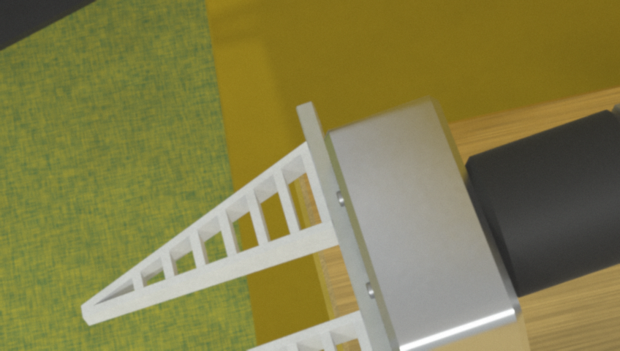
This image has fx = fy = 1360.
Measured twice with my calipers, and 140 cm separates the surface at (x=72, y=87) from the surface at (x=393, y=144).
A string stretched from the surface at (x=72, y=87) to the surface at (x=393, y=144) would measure 140 cm.
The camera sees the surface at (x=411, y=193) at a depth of 45.8 cm.
